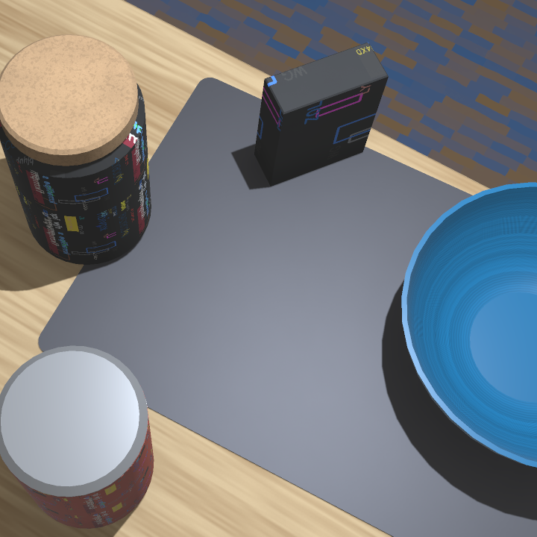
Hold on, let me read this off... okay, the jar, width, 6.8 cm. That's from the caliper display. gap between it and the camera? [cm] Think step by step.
Physical size ≈ 6.8 cm (from the question)
Edge pixels: (10, 171), (145, 126)
Size in pixels = √((145 - 10)² + (171 - 126)²) = 142 px
Focal length ≈ 970 px
Depth = focal length × physical size / size in pixels = 970 × 6.8 / 142 = 46.5 cm
